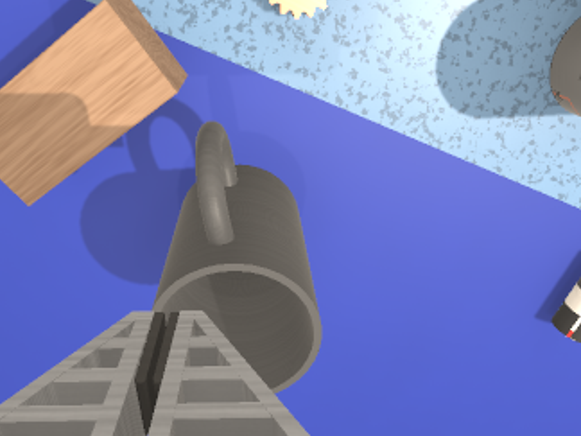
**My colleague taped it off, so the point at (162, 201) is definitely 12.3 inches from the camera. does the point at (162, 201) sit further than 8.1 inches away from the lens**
yes

